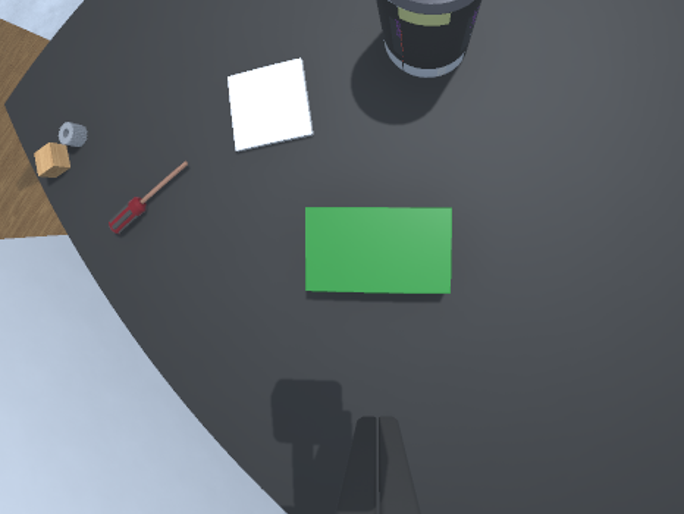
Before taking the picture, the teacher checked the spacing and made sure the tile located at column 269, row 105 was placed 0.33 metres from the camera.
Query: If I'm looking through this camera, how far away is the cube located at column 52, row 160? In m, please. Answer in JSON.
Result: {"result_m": 0.35}
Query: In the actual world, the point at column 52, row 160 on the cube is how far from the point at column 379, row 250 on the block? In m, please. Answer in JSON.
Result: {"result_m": 0.32}
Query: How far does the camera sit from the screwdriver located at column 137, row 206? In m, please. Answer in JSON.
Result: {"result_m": 0.35}
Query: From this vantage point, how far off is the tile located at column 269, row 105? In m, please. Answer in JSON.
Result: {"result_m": 0.33}
